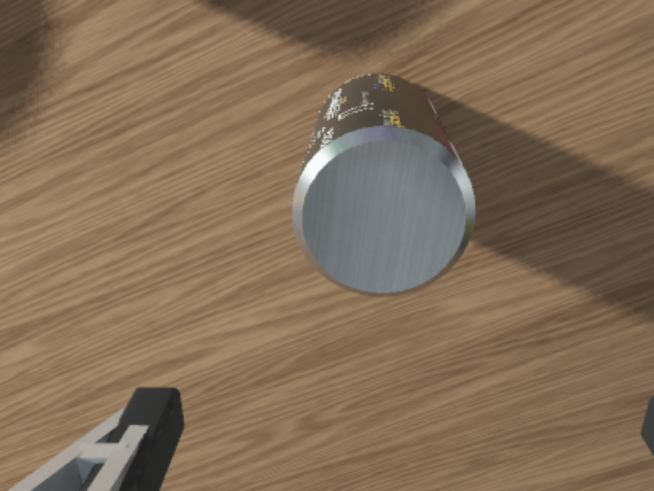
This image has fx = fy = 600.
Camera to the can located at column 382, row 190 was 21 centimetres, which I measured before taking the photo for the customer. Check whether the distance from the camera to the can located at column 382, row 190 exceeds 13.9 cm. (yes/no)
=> Yes
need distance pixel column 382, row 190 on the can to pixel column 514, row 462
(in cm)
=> 29.4 cm
